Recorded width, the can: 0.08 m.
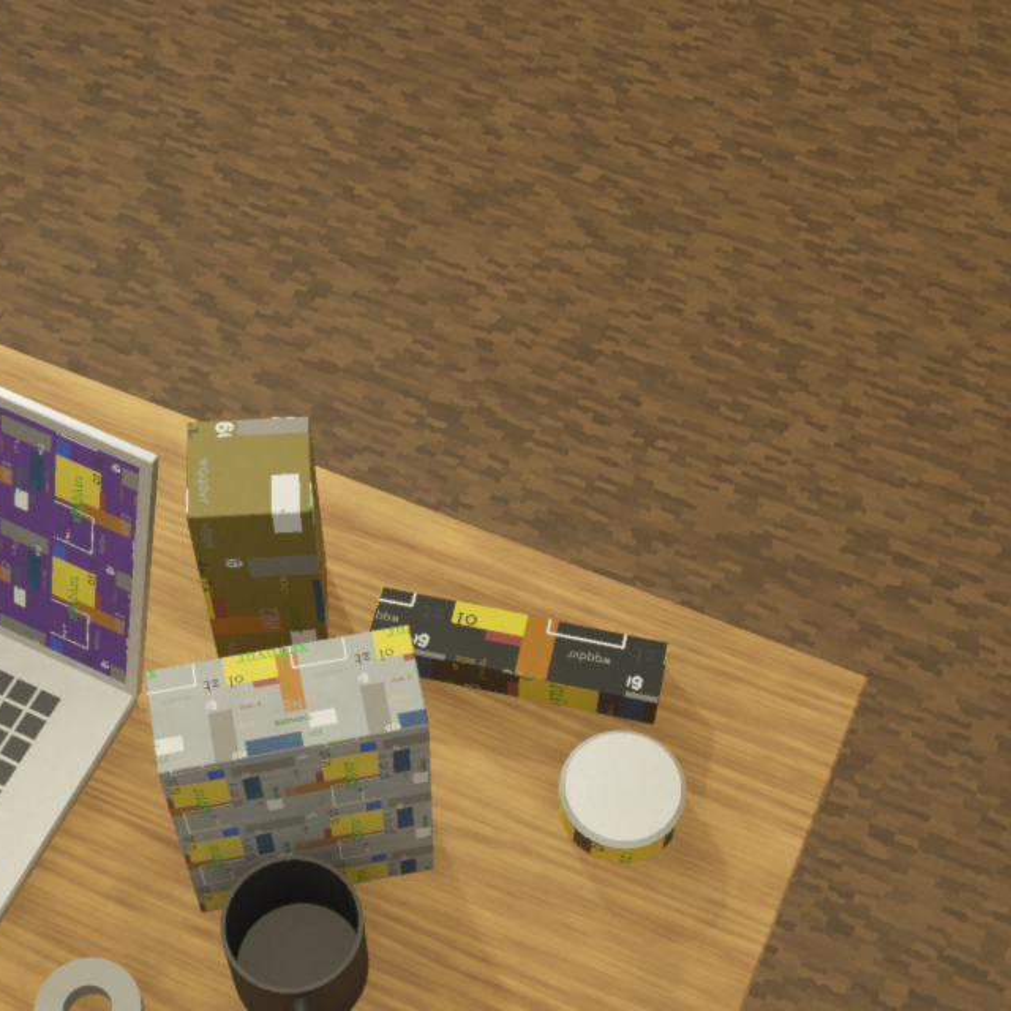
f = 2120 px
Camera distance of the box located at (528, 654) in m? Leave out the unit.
1.42
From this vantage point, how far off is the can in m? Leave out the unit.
1.37
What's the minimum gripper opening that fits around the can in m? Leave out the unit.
0.08
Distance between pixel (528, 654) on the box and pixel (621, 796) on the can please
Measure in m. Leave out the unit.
0.12
